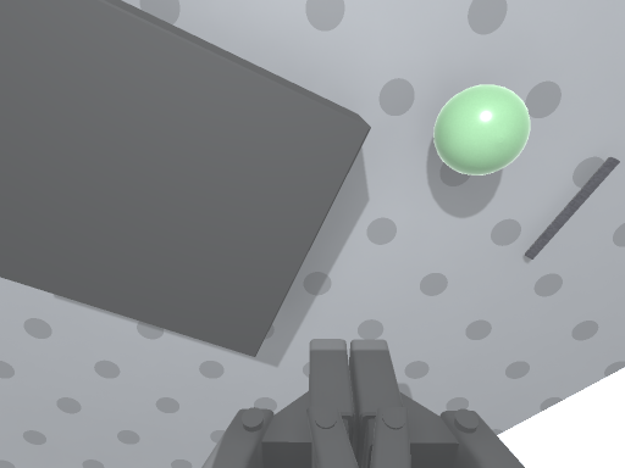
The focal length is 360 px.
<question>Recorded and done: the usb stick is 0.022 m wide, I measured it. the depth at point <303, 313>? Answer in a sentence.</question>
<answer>The camera is 0.232 m from point <303, 313>.</answer>
